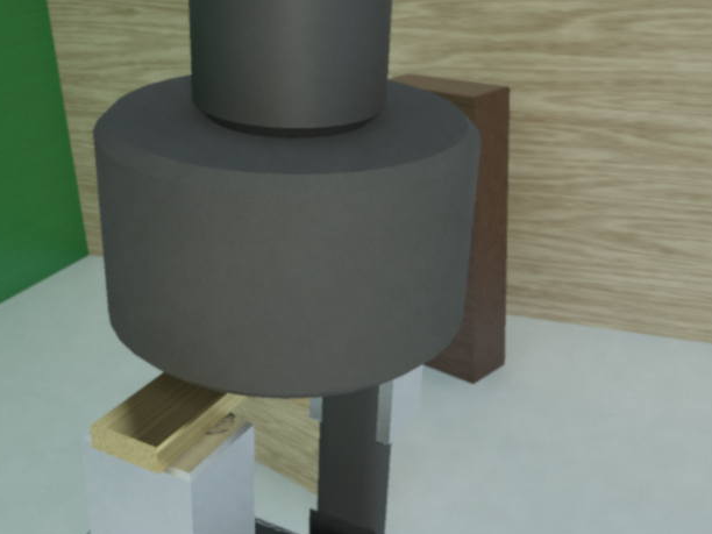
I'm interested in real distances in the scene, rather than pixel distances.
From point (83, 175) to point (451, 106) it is 3.179 m.
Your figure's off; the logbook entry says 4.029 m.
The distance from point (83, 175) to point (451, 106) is 4.029 m.
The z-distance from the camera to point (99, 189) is 0.241 m.
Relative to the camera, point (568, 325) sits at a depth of 3.379 m.
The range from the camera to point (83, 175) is 4.09 m.
